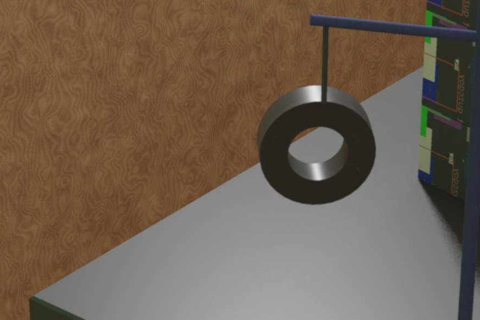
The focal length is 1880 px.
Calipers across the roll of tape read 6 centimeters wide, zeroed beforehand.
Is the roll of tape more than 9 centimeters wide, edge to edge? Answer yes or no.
no

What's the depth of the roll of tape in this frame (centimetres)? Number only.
99

